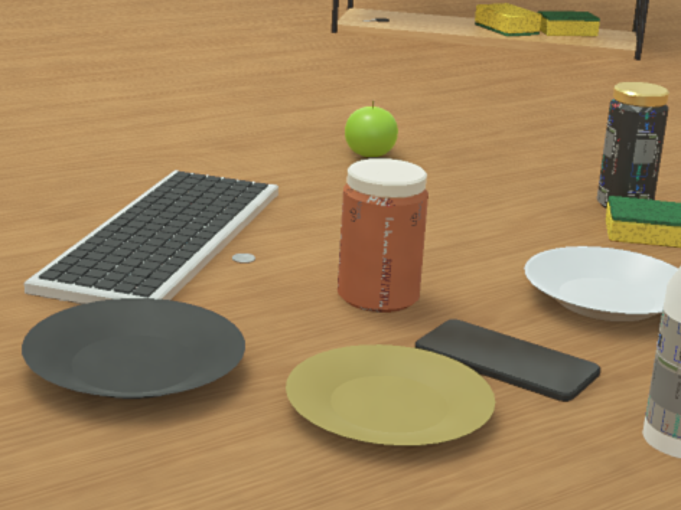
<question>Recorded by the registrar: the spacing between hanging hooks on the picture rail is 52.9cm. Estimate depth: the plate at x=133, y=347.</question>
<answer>The camera is separated from the plate at x=133, y=347 by 105.9cm.</answer>
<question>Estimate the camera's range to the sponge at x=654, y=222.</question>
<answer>The camera sees the sponge at x=654, y=222 at a depth of 135.5cm.</answer>
